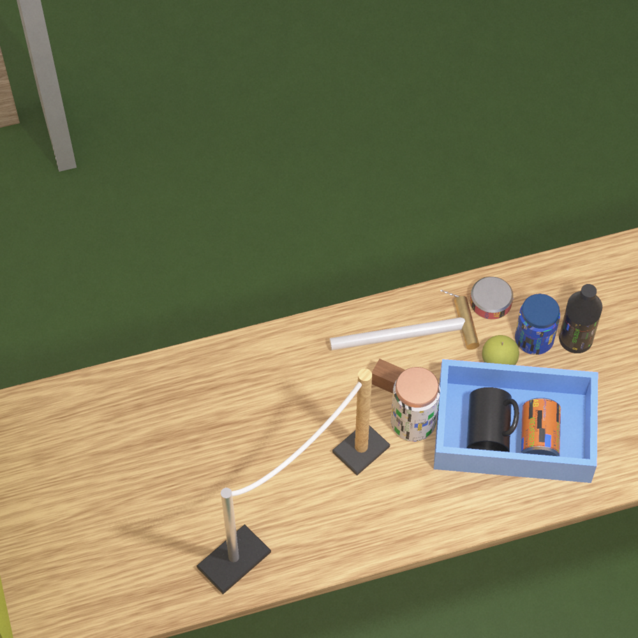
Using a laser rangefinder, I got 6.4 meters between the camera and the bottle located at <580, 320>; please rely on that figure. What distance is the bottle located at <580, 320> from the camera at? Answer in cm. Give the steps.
Depth ≈ 640.0 cm, as given
No estimate is needed, so the answer is 640.0 cm.
